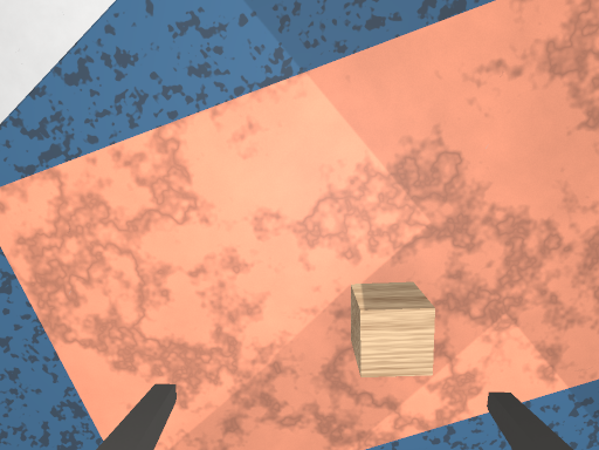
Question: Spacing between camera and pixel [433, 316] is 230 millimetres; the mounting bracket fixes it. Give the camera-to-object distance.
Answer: The camera is 230 millimetres from pixel [433, 316].

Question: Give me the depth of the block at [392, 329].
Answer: Depth: 232 millimetres.

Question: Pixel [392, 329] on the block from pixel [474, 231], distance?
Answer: 95 millimetres

